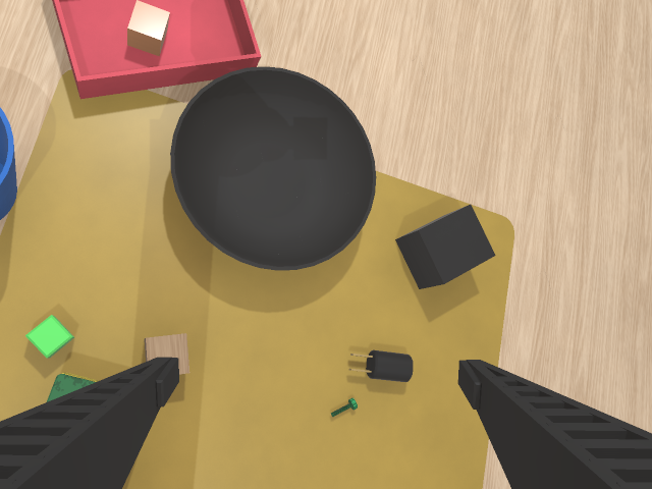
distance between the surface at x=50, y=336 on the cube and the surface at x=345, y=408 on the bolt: 0.24m
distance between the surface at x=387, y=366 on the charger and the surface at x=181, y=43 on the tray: 0.33m
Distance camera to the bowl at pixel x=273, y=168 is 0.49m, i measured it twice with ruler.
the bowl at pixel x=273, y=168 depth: 0.49m
